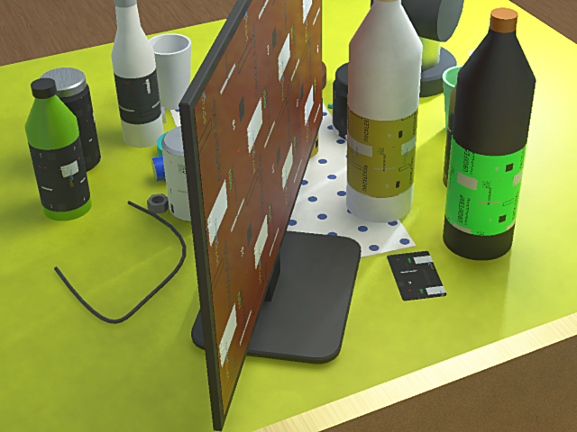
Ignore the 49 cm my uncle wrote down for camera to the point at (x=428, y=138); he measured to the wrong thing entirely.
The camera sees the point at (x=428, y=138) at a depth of 141.4 cm.
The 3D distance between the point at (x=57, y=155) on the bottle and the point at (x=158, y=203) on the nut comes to 14.7 cm.
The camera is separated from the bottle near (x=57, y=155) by 121.2 cm.
